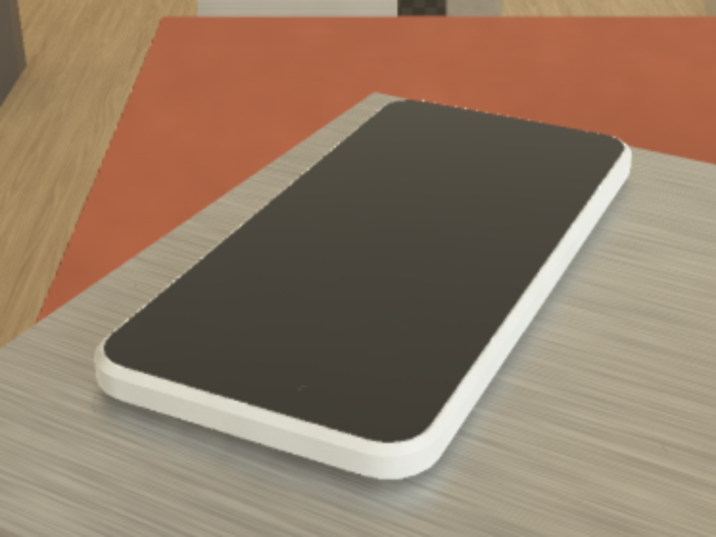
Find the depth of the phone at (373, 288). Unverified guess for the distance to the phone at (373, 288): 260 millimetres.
Its depth is about 267 millimetres.
